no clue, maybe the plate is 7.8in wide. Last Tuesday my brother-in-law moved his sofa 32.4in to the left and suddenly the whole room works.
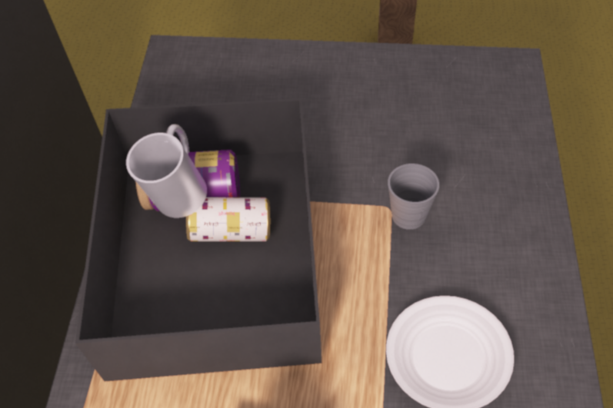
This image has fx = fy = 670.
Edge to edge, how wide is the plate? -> I'd put it at 6.9in.
